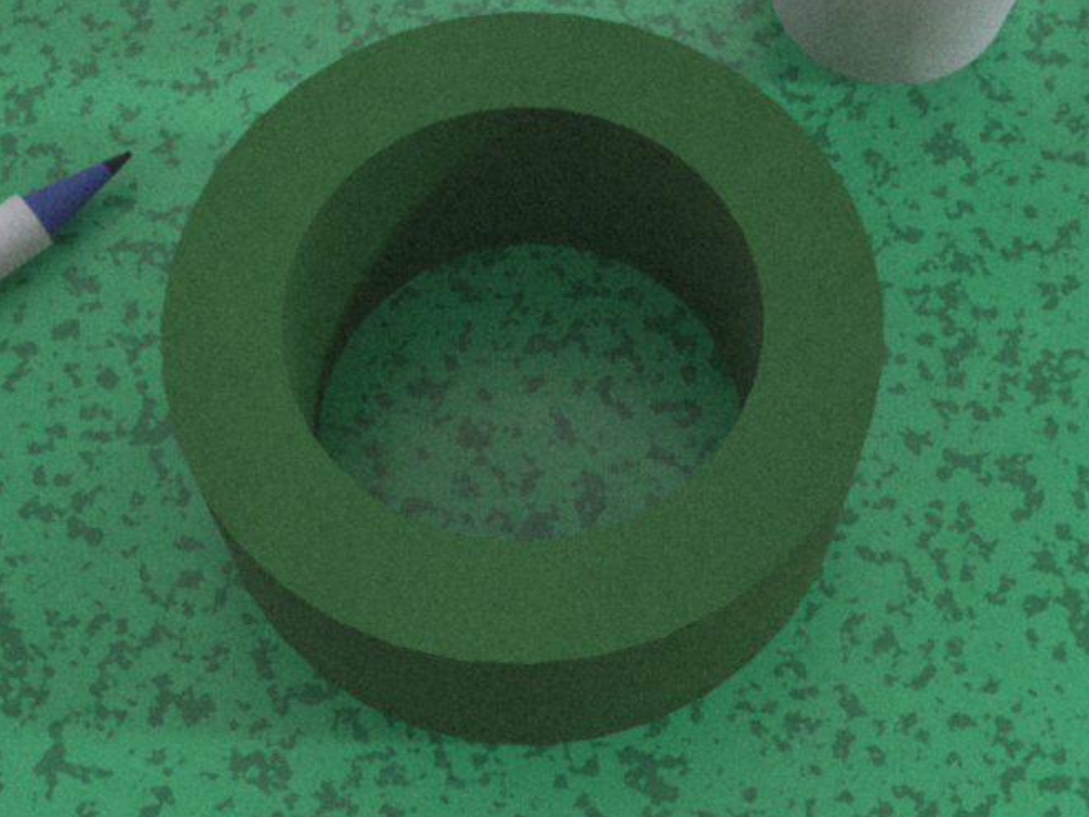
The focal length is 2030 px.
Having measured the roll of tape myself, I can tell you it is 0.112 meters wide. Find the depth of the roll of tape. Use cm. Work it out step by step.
True size = 11.2 cm (from the question)
Endpoints: (216, 524), (857, 215)
Size in the image = sqrt((857 - 216)^2 + (524 - 215)^2) = 712 px
Depth = focal length * true size / size in the image = 2030 * 11.2 / 712 = 31.9 cm
